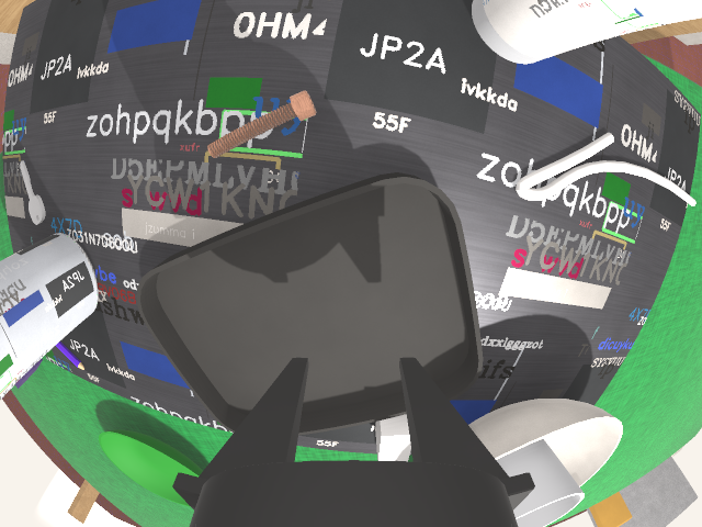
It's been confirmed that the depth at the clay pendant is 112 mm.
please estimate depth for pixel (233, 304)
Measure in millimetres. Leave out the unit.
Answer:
160
